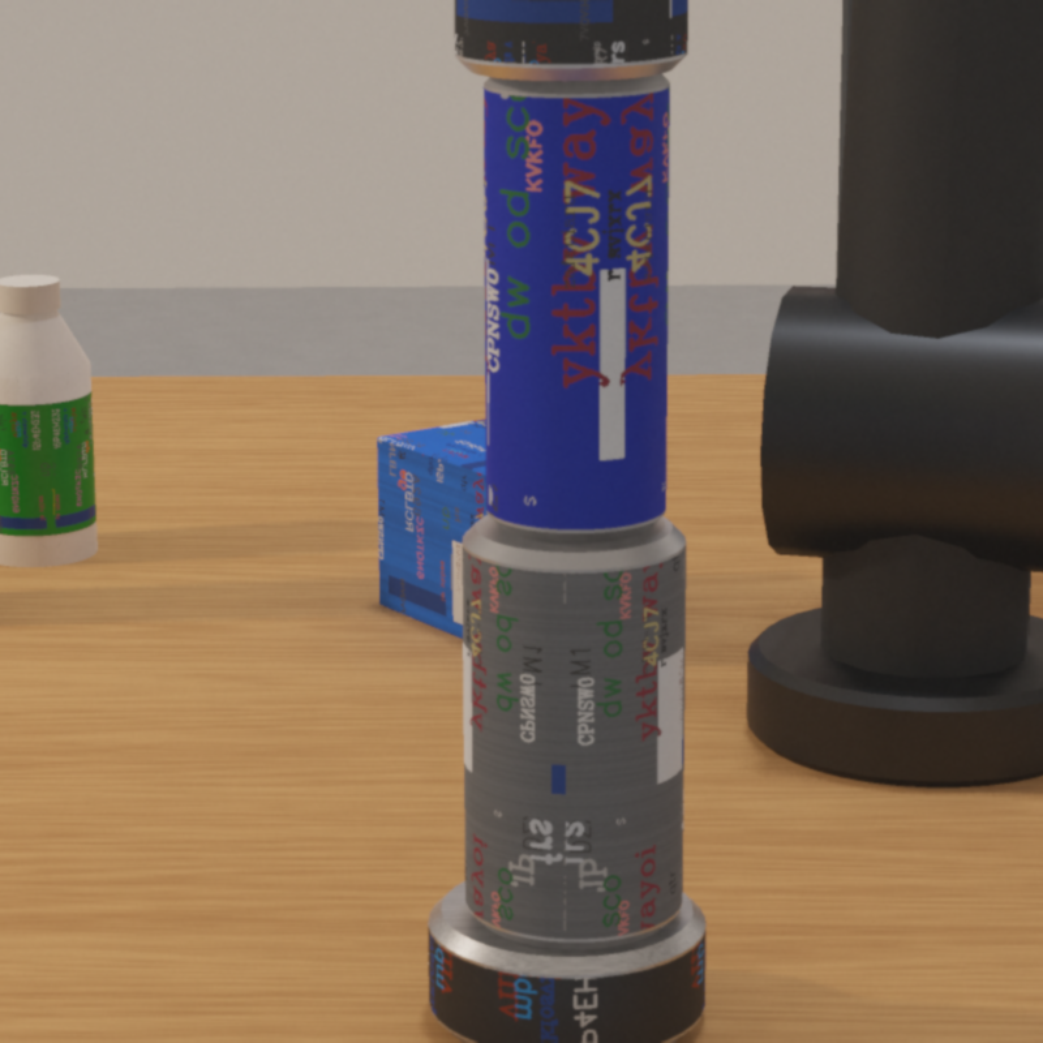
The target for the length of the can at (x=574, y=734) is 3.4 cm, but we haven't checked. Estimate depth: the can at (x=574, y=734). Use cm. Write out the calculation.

Real size ~ 12.2 cm
Endpoints: (571, 948), (574, 544)
Size in pixels = sqrt((574 - 571)**2 + (948 - 544)**2) = 404 px
Focal length ~ 3090 px
Depth = focal length * real size / size in pixels = 3090 * 12.2 / 404 = 93.3 cm
